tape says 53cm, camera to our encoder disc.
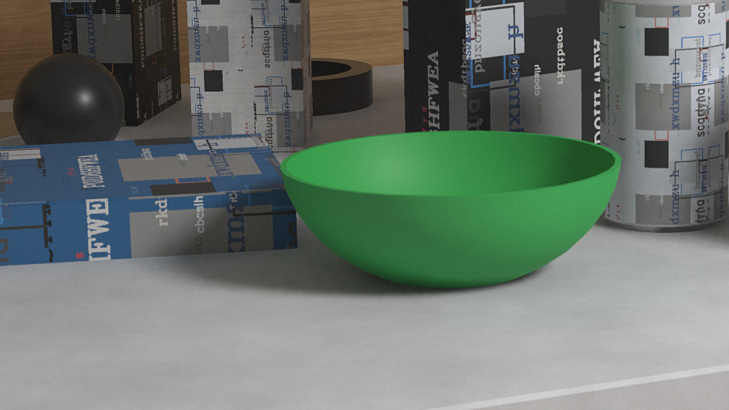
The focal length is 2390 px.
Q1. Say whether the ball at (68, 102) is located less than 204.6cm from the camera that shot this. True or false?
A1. True

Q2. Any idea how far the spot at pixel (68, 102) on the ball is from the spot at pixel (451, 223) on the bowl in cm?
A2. 40.4cm

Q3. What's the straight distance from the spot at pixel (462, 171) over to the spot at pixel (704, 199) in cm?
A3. 12.4cm

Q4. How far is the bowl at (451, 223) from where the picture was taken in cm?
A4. 106.7cm

